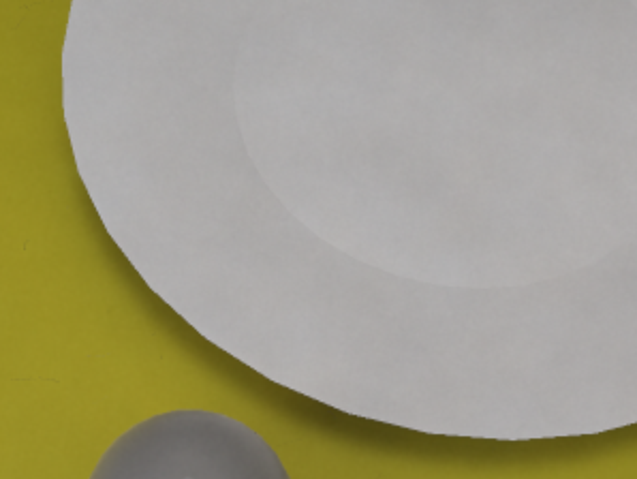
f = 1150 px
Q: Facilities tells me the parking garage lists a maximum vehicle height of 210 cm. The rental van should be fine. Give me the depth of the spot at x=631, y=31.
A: It's 42.6 cm away.
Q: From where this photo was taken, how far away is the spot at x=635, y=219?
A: About 38.5 cm.
